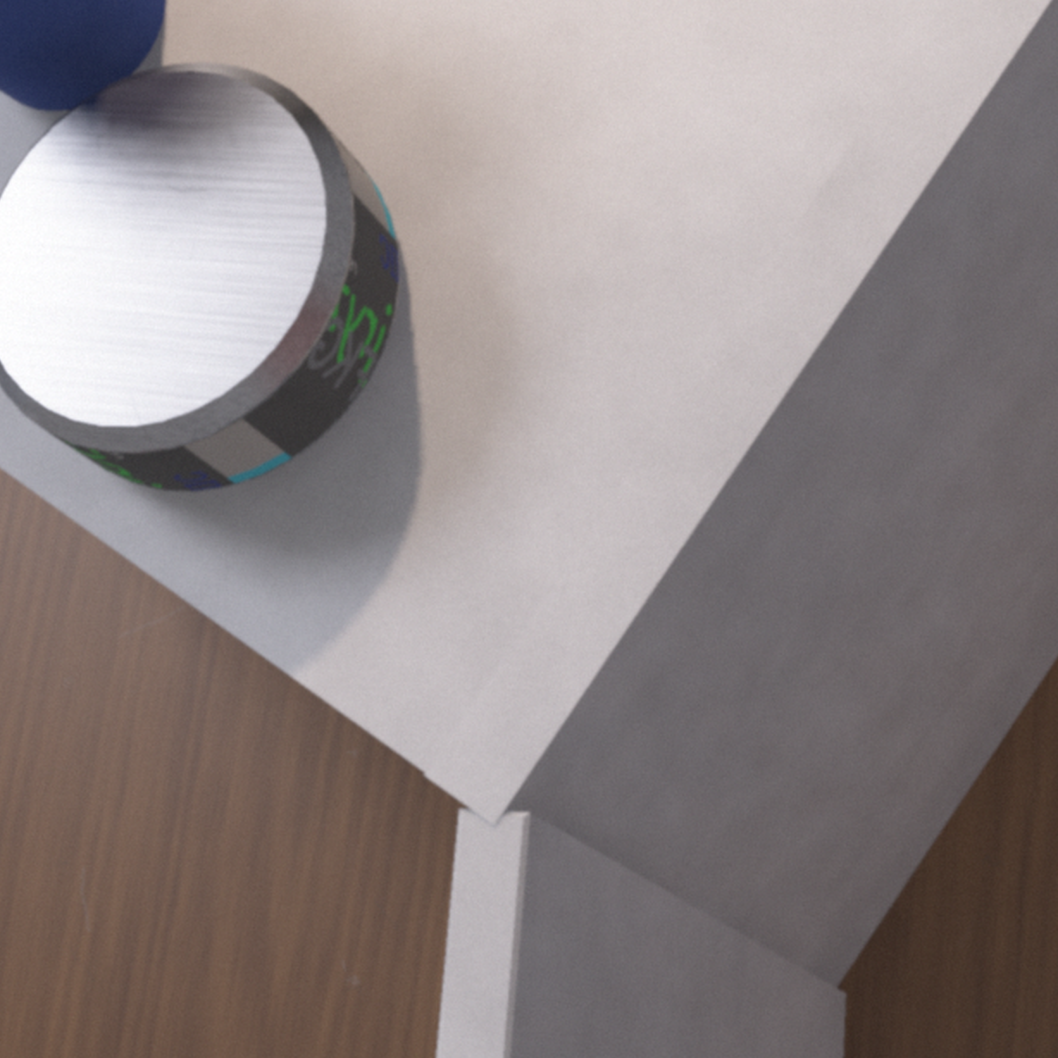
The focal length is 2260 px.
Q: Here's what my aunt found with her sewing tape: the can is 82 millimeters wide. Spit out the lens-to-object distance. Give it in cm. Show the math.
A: True span = 8.2 cm (given)
Opposite edges: (41, 426), (334, 133)
Apparent span = √((334 − 41)² + (426 − 133)²) = 414 px
Distance from the camera = focal length × true span / apparent span = 2260 × 8.2 / 414 = 44.8 cm
